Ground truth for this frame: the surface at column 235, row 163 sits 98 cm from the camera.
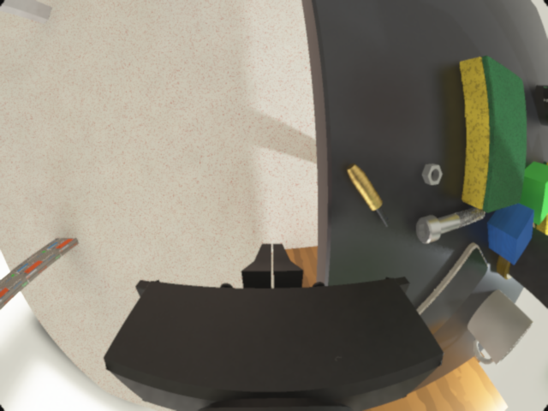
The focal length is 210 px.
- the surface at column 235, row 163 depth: 98 cm
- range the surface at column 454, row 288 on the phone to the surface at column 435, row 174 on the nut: 13 cm
